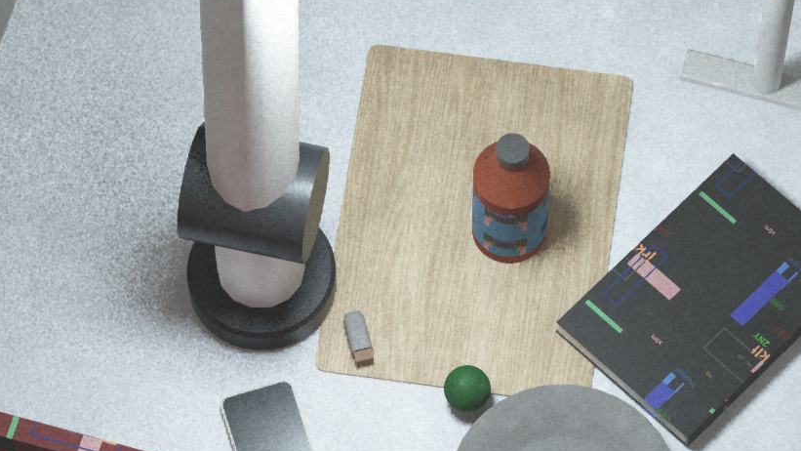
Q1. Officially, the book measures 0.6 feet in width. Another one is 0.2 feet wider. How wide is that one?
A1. 0.8 feet

